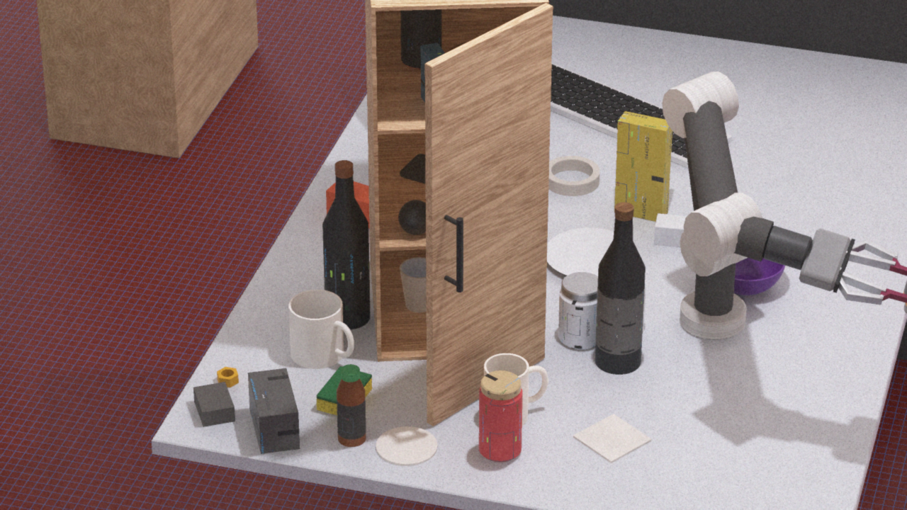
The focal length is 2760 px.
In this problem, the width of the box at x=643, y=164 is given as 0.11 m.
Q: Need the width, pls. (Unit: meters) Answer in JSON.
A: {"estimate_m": 0.11}
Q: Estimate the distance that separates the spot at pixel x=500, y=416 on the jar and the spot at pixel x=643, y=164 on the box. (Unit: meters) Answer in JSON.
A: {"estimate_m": 0.85}
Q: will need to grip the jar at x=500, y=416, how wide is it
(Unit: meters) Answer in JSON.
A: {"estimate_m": 0.07}
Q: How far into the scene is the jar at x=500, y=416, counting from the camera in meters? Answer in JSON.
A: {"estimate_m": 4.79}
